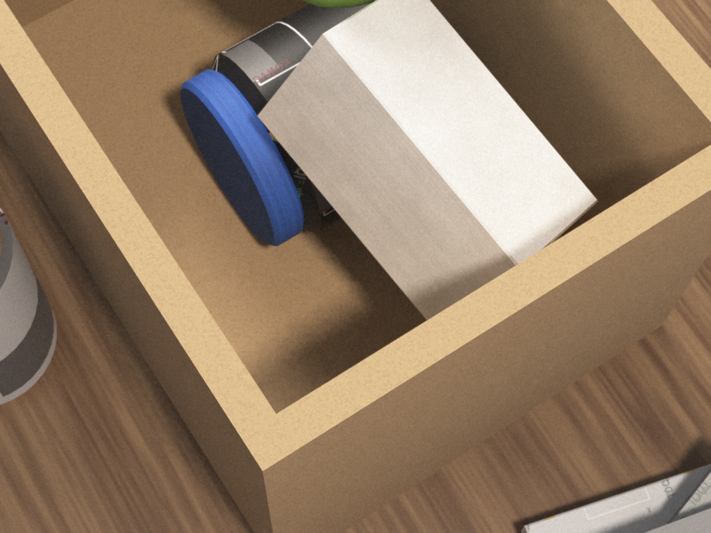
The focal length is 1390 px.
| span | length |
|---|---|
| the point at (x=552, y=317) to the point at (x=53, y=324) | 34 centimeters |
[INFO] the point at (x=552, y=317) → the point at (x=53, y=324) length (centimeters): 34
